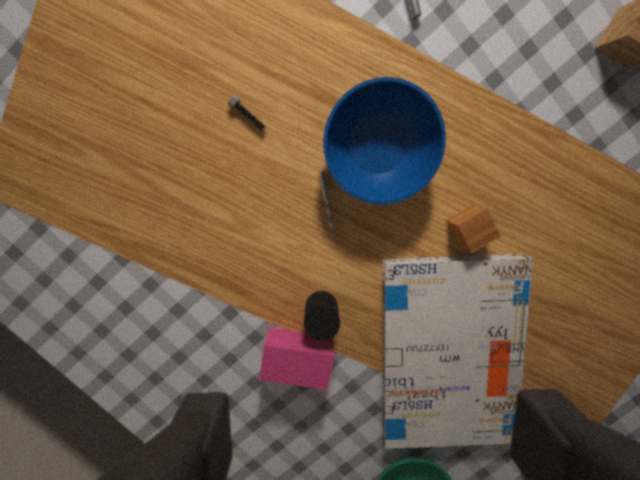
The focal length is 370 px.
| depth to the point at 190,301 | 37 cm |
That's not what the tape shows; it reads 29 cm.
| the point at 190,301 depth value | 29 cm |
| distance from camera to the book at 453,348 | 29 cm |
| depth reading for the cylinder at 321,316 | 26 cm |
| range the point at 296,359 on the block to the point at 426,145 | 18 cm |
